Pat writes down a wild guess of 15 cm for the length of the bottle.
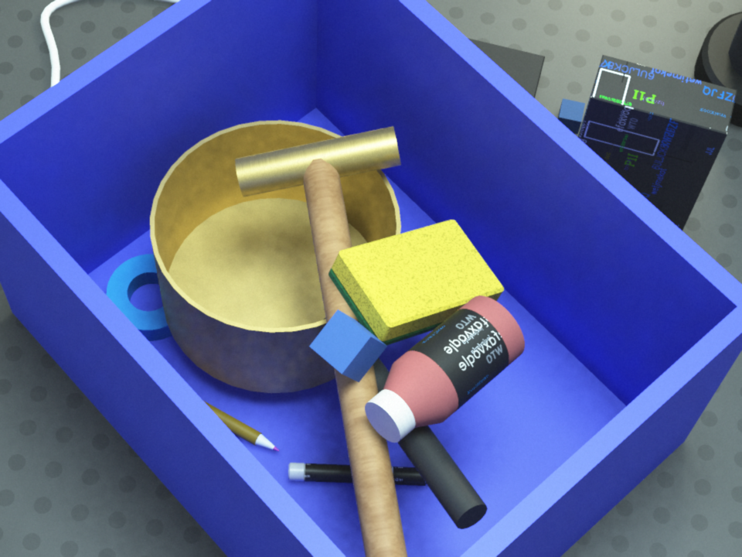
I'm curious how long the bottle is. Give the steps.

Distance ≈ 92.0 cm
Edge pixels: (375, 428), (510, 314)
Span in pixels = √((510 − 375)² + (428 − 314)²) = 177 px
Focal length ≈ 1500 px
Real span = distance × span in pixels / focal length = 92.0 × 177 / 1500 = 10.9 cm
